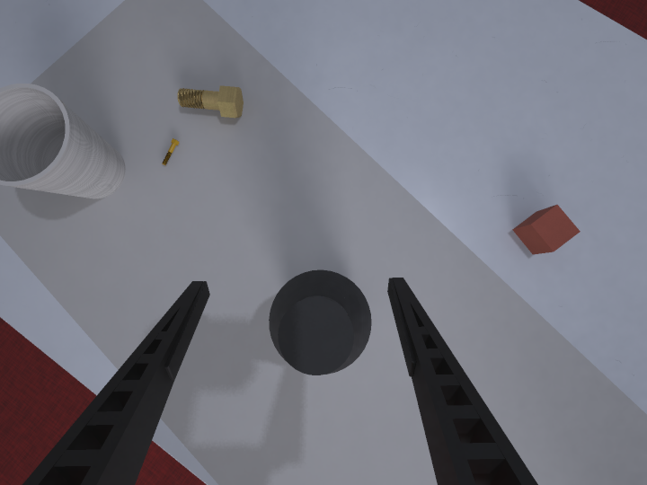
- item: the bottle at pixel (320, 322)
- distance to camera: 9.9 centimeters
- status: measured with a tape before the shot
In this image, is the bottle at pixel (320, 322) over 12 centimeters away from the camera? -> No
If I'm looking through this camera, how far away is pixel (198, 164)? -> Roughly 22.8 centimeters
